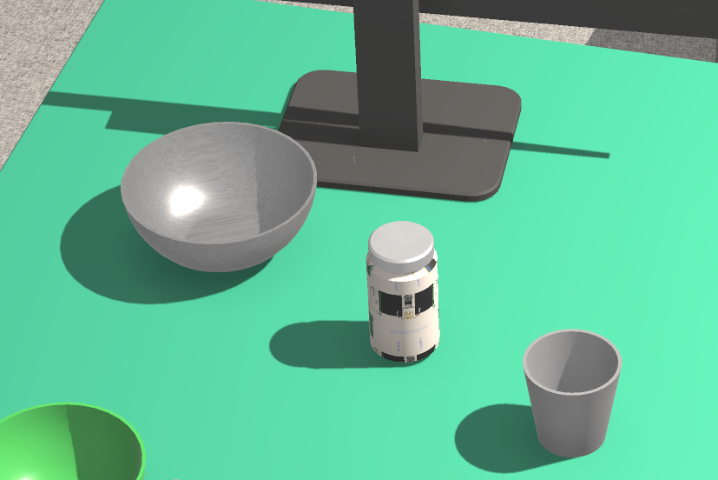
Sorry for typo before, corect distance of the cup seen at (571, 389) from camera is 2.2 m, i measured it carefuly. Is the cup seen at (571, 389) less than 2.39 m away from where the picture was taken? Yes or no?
Yes

